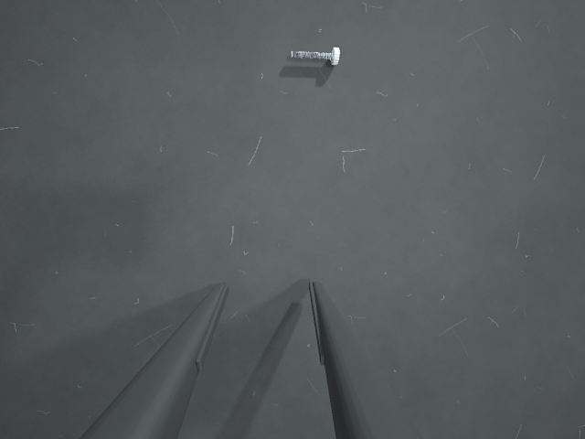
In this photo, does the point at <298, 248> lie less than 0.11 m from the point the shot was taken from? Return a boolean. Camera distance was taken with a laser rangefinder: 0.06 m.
True
